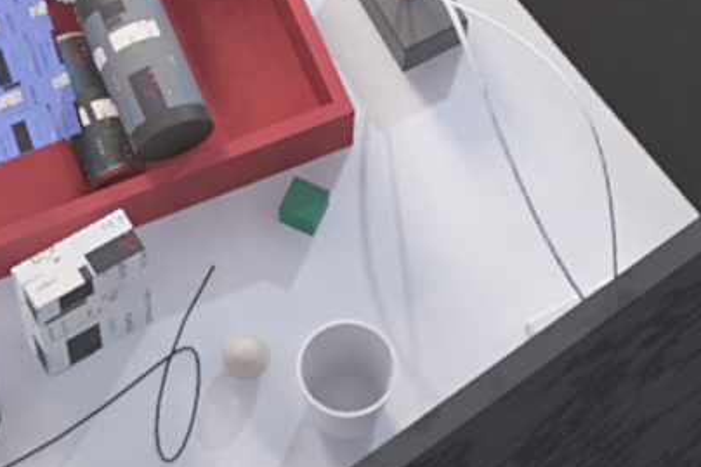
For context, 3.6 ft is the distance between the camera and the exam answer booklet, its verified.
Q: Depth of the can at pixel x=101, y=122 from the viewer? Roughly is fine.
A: 9 ft
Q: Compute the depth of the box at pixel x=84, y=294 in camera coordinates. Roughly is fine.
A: 8 ft
